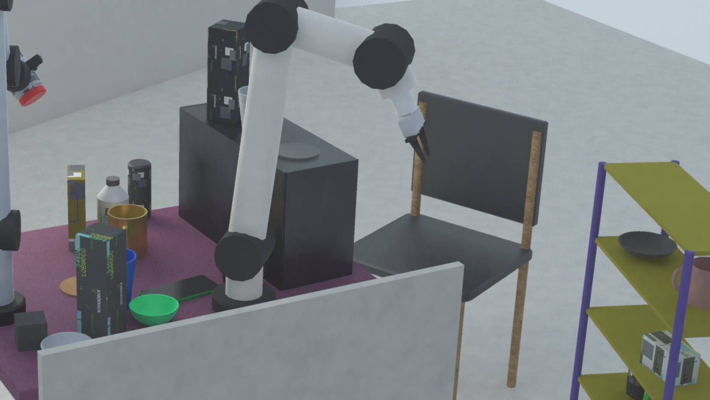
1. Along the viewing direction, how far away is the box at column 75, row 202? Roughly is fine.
3.2 metres
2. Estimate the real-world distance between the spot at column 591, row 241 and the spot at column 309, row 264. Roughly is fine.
0.9 metres
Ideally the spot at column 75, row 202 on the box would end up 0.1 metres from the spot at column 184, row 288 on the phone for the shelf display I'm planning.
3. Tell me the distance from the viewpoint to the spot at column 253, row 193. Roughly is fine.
2.9 metres
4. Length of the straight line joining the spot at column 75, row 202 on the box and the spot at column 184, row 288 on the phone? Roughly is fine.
0.3 metres
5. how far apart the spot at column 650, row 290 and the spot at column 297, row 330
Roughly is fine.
1 metre
